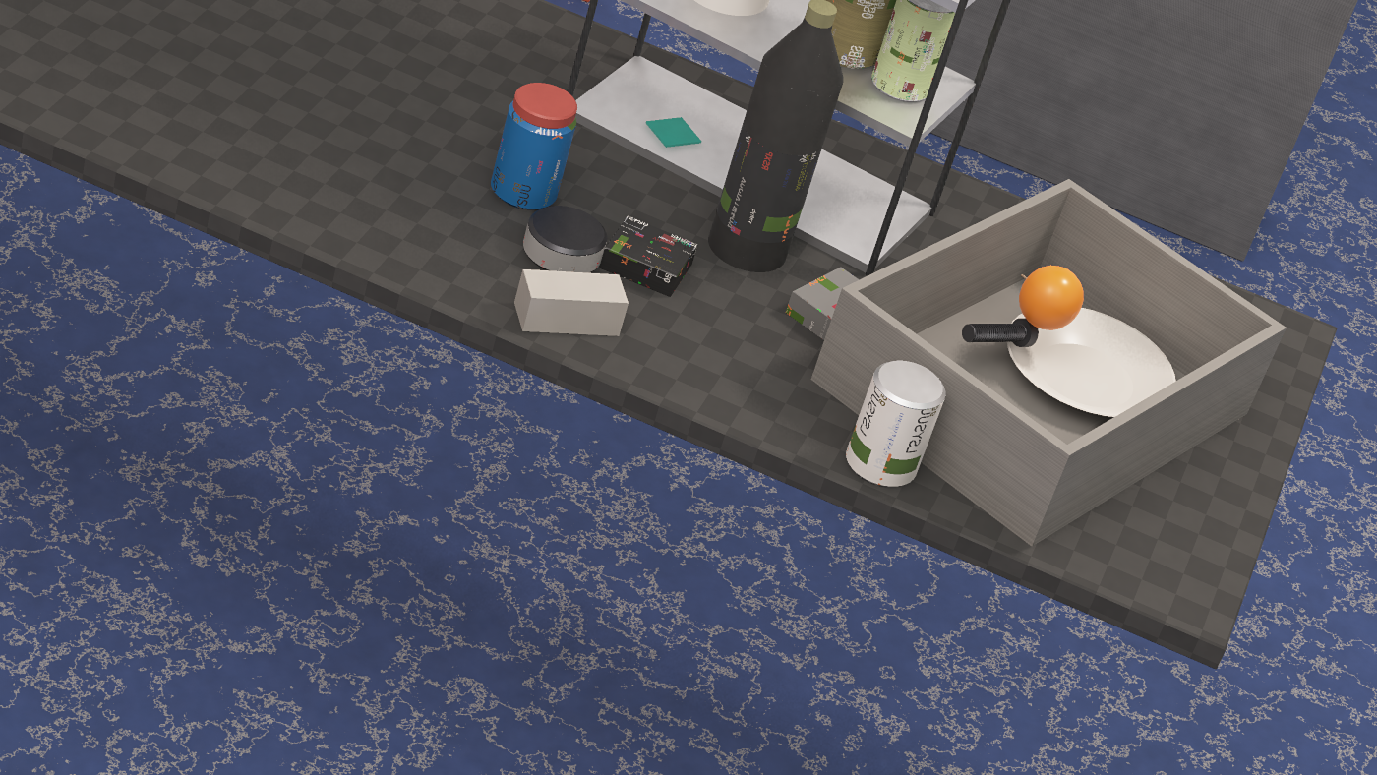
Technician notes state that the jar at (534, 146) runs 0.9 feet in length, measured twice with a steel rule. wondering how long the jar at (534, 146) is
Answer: 0.9 feet end to end.
